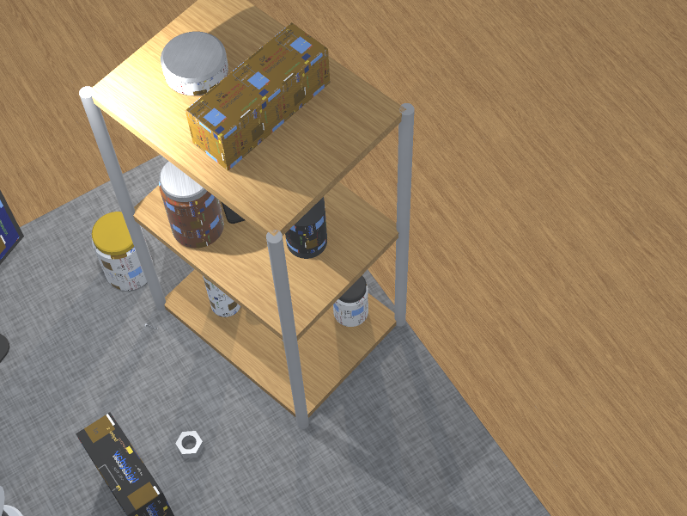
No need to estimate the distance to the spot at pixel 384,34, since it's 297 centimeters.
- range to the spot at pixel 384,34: 297 centimeters
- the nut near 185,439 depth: 164 centimeters
